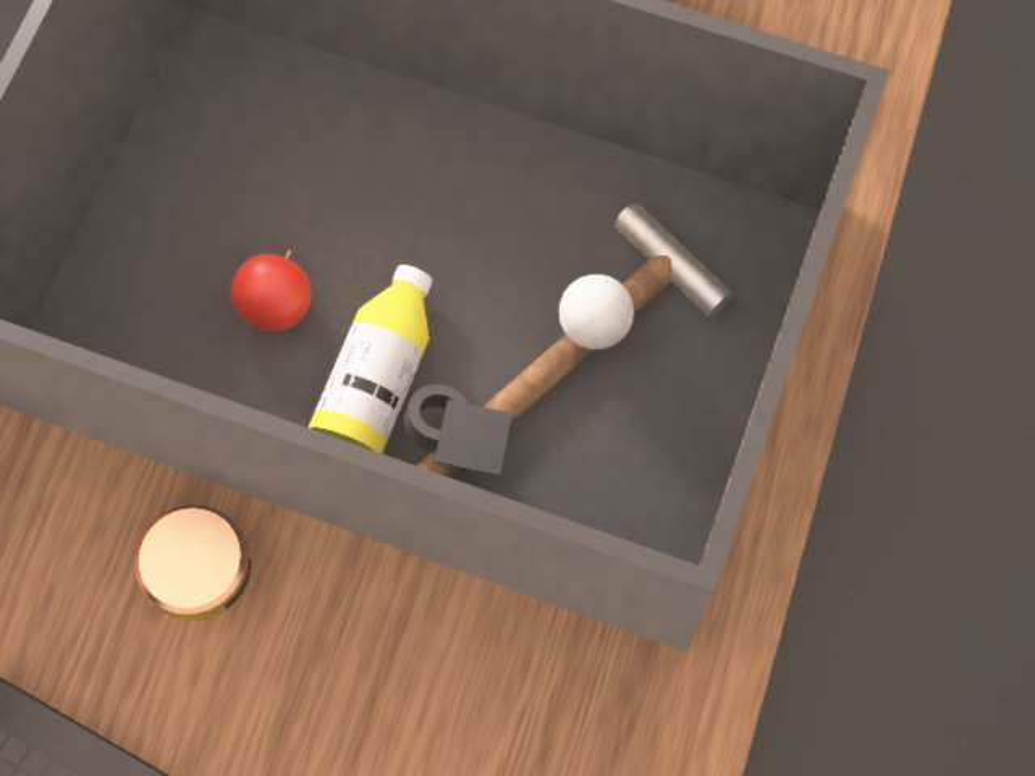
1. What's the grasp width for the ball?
approximately 0.06 m
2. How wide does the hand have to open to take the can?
approximately 0.09 m
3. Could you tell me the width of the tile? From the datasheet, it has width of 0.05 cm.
About 0.05 m, going by the photo. Is 0.05 cm a typo?
